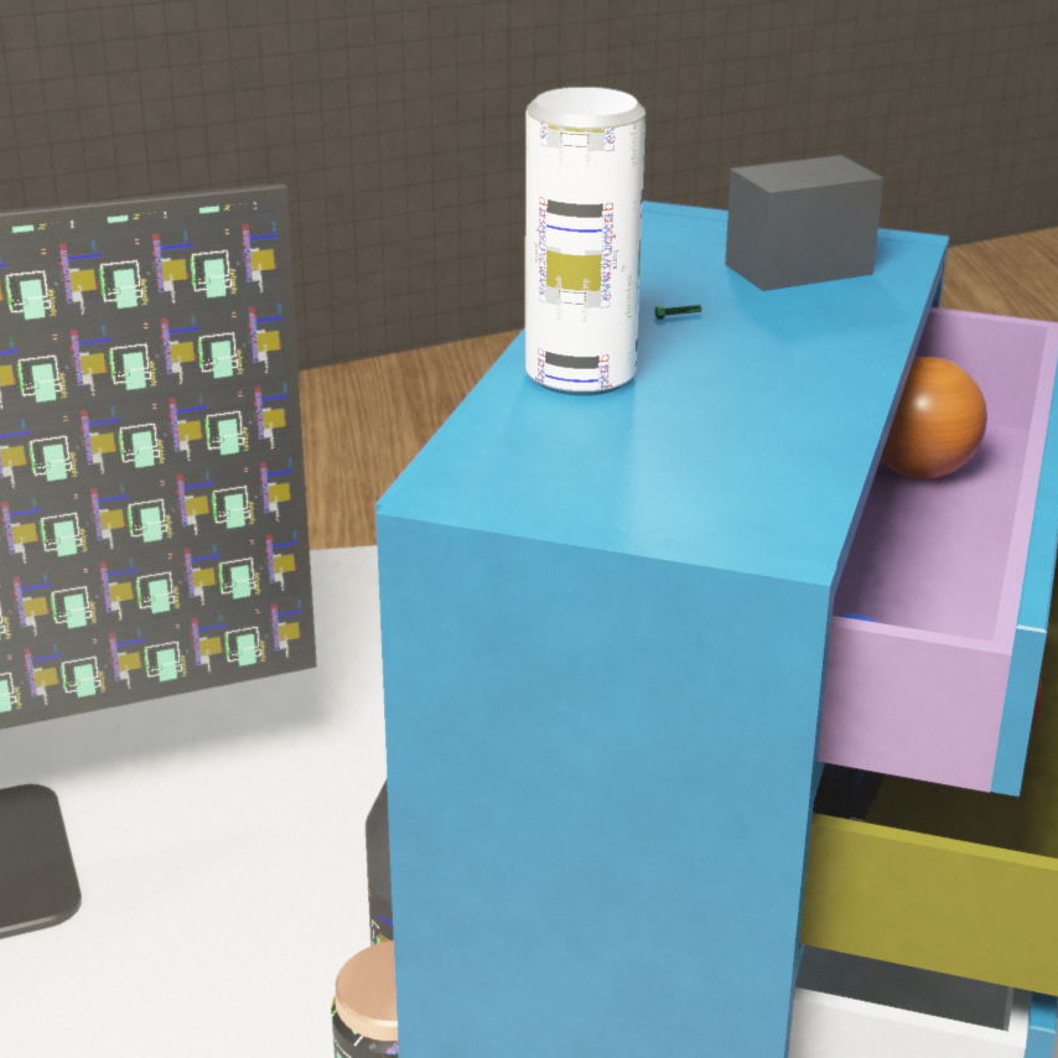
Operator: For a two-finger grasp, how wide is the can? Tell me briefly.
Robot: Maybe 51 mm.
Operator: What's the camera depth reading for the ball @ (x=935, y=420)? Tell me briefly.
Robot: Looks like 963 mm.
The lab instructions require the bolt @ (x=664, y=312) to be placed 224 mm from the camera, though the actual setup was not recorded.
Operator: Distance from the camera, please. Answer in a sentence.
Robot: The camera is 935 mm from the bolt @ (x=664, y=312).
